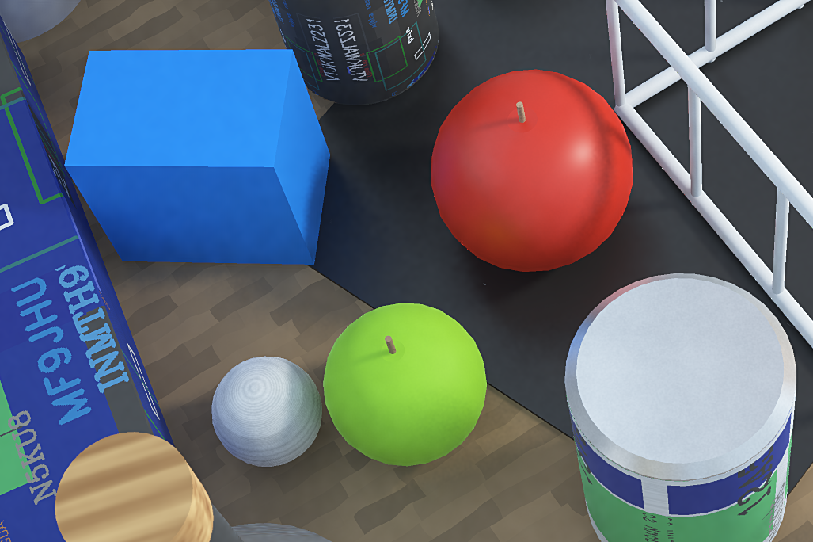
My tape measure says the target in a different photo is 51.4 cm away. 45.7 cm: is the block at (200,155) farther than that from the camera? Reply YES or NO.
YES

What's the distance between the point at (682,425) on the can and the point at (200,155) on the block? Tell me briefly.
Roughly 22.5 cm.

